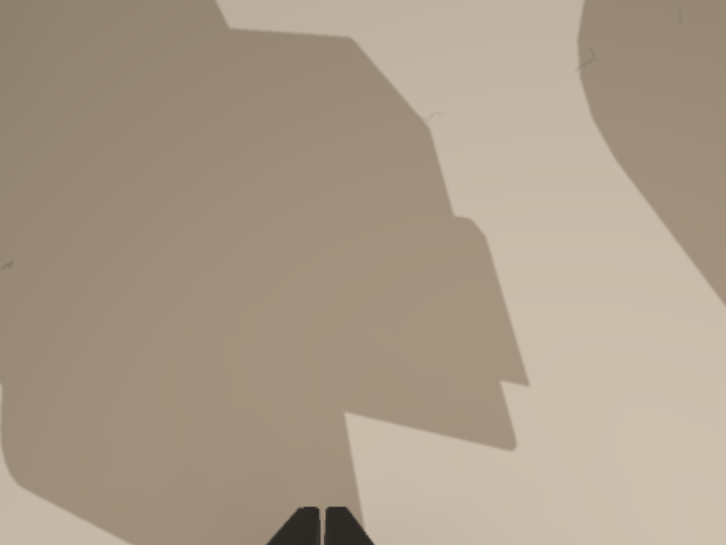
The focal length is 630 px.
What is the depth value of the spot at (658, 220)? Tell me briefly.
Roughly 0.091 meters from the viewpoint.
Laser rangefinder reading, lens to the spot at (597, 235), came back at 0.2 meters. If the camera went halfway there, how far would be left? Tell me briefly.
Going by the figure you gave, it's 0.1 meters.
